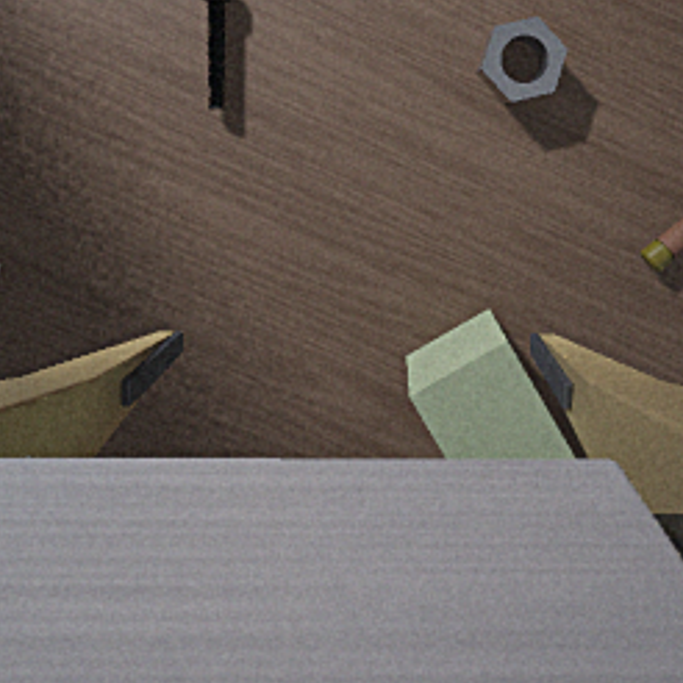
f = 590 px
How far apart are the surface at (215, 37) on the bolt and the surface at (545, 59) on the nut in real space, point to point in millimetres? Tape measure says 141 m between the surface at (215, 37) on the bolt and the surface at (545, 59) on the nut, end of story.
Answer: Roughly 141 mm. The 141 m figure must have the wrong number or unit.
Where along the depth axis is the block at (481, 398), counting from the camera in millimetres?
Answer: About 241 mm.
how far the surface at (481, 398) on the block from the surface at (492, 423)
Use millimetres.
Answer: About 11 mm.
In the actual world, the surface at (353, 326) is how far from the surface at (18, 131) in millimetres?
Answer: About 173 mm.
